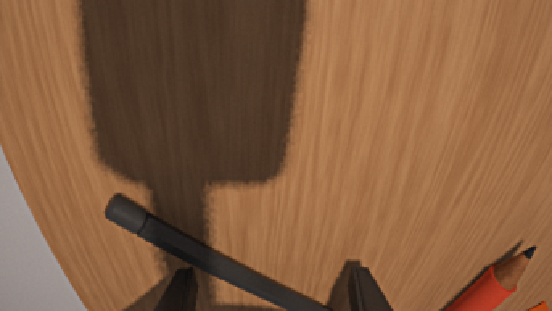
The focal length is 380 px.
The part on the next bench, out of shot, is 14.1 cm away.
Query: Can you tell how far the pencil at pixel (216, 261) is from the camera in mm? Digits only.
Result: 112
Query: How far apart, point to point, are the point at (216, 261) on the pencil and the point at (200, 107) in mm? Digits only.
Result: 51
